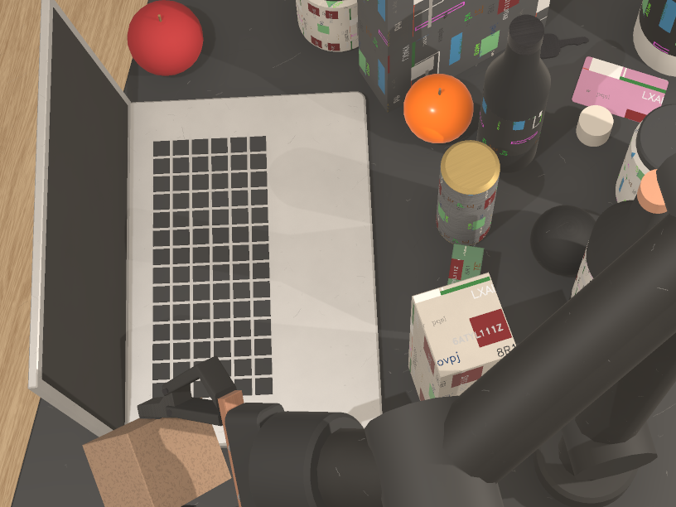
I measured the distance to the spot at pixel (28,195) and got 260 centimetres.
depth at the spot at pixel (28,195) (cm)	260
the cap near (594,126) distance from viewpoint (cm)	164.1
